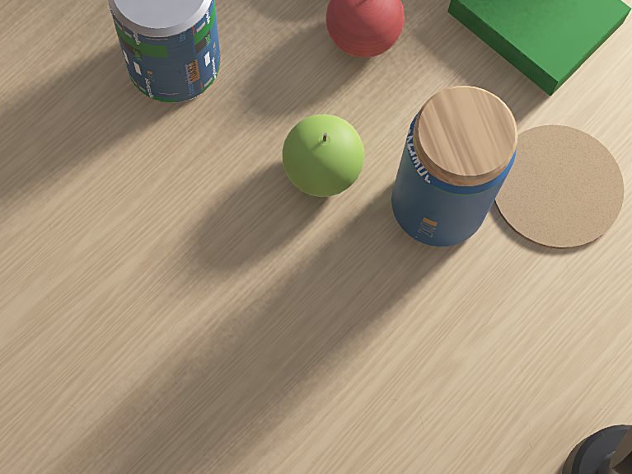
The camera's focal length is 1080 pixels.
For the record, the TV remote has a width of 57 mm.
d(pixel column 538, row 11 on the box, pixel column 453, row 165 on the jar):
225 mm
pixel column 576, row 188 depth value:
825 mm
